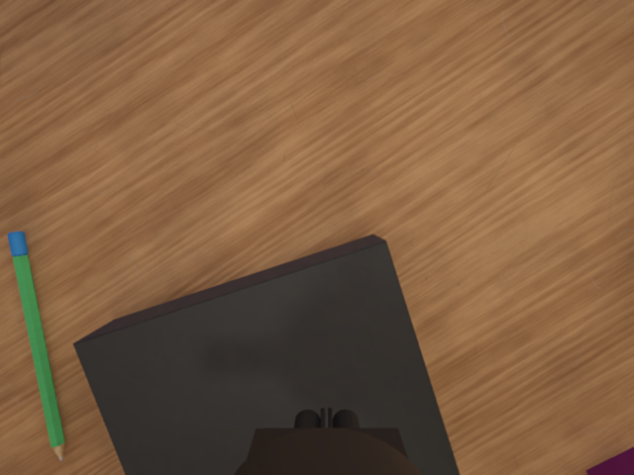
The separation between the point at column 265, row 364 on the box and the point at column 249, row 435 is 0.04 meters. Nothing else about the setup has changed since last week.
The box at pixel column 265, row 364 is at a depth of 0.2 meters.
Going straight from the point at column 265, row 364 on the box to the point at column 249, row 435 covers 0.04 meters.
